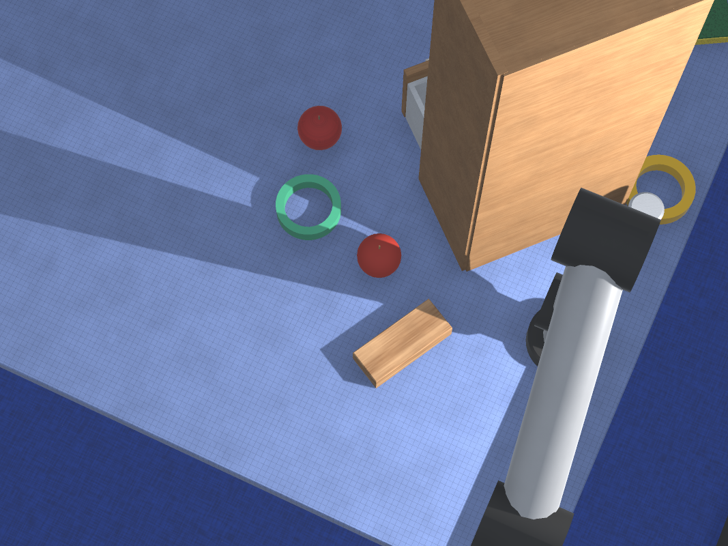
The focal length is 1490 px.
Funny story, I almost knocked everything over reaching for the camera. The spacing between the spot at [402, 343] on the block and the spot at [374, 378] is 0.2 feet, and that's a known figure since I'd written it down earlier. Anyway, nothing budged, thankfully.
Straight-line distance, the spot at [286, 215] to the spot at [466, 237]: 0.9 feet.
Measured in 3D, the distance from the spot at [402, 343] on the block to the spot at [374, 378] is 0.2 feet.
